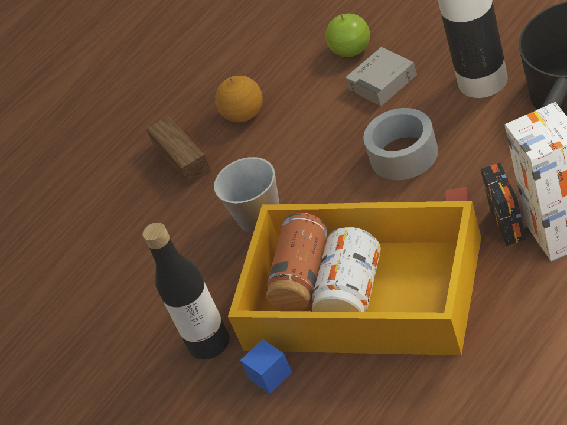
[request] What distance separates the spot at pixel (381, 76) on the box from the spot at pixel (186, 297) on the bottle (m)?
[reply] 0.55 metres
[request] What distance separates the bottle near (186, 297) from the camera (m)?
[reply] 1.82 metres
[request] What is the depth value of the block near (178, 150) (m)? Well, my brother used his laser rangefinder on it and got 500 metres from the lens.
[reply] That 500 metres doesn't fit this picture. I'd estimate 2.16 metres.
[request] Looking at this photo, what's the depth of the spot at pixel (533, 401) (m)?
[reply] 1.73 metres
